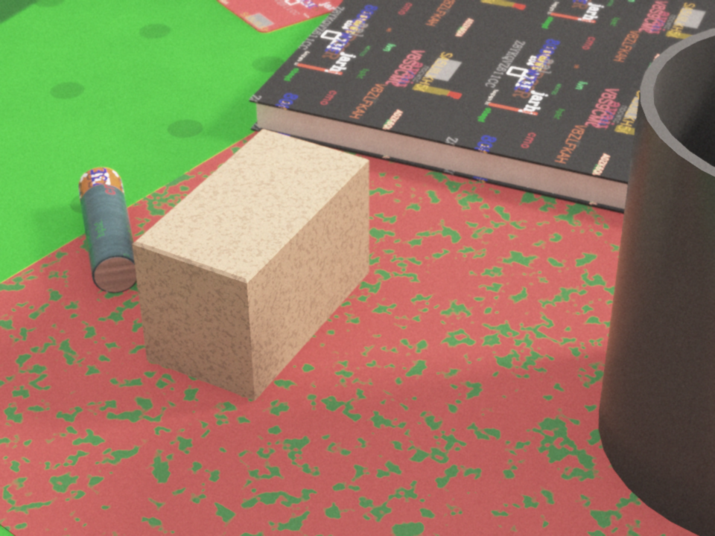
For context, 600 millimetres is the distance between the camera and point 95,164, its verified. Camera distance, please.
600 millimetres
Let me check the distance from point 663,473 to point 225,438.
139 millimetres
